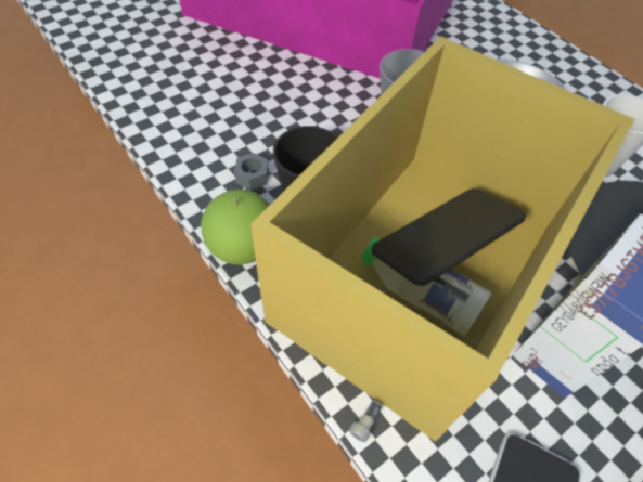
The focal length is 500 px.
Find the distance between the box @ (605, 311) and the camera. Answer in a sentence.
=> It's about 37.7 cm away.
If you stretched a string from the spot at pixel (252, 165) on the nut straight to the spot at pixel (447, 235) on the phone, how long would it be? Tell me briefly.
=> approx 26 cm
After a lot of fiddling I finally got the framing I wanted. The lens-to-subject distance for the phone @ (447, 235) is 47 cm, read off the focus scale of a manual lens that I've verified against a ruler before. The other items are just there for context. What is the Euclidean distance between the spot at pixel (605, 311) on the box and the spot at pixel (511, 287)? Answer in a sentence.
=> I get 15.5 cm.
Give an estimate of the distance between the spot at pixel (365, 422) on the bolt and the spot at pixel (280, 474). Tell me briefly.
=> Straight line: 62.8 cm.
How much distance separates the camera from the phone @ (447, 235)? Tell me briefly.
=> 47 cm.
